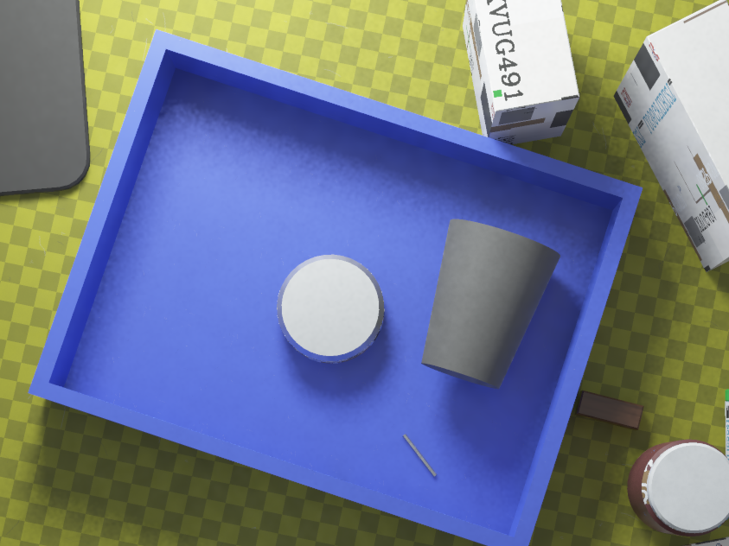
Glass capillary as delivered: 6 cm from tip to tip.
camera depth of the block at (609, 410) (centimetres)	160
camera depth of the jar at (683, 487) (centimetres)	149
